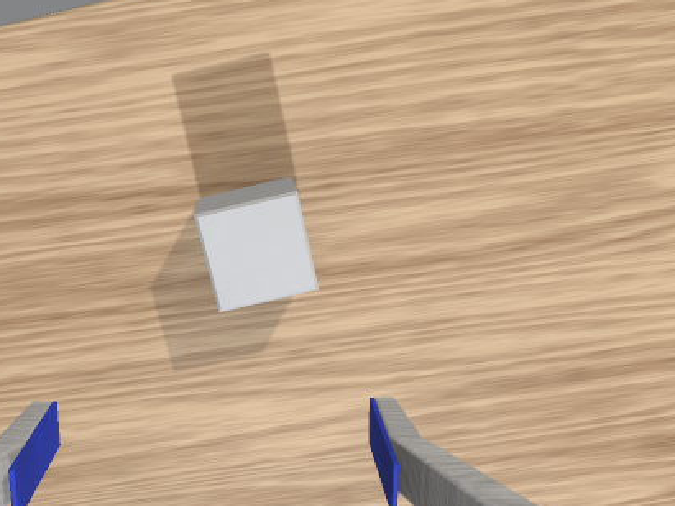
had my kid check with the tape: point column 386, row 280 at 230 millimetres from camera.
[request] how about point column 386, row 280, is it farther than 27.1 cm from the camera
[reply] No
